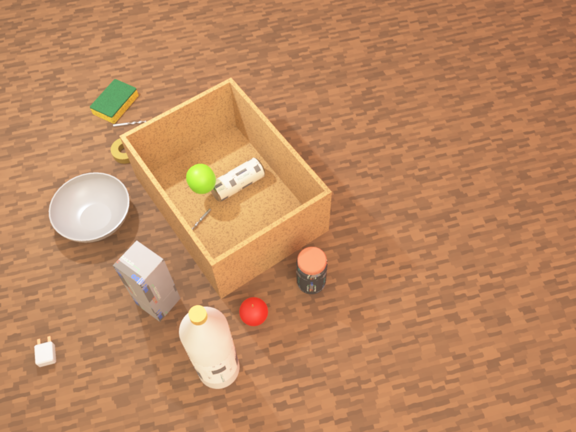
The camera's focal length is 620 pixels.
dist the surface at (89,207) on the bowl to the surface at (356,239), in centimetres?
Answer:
approx. 65 centimeters
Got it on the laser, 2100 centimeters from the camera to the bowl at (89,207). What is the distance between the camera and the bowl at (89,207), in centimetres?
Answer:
Roughly 150.4 centimeters. The 2100 centimeters figure must have the wrong number or unit.
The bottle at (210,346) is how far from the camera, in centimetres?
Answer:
approx. 107.5 centimeters
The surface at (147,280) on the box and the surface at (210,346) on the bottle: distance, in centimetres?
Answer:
approx. 21.3 centimeters
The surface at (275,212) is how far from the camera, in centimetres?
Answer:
approx. 148.8 centimeters
